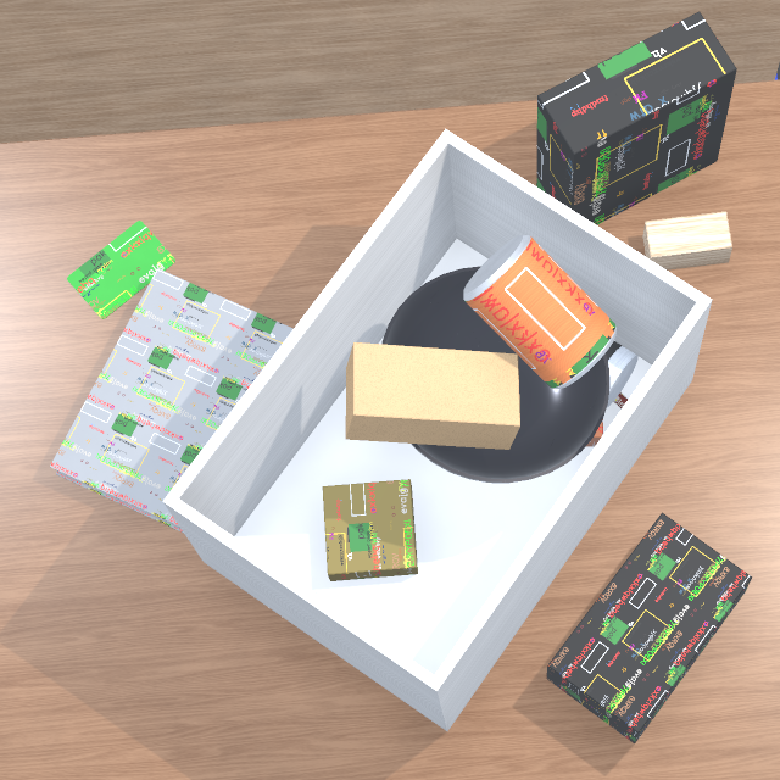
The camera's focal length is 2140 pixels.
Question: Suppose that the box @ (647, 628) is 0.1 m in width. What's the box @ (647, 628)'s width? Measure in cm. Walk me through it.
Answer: Real span = 10.0 cm (from the question)
No estimate is needed, so the answer is 10.0 cm.
